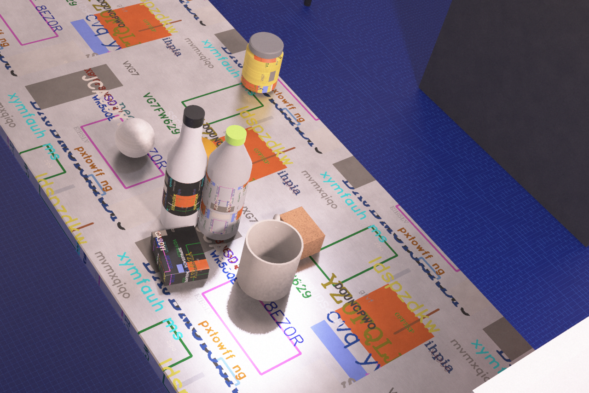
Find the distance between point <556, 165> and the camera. around 2.84 m
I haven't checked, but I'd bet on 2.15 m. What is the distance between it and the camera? around 2.84 m
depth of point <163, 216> around 1.37 m
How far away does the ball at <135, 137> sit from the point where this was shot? around 1.42 m
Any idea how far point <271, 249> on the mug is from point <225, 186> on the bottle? around 0.14 m
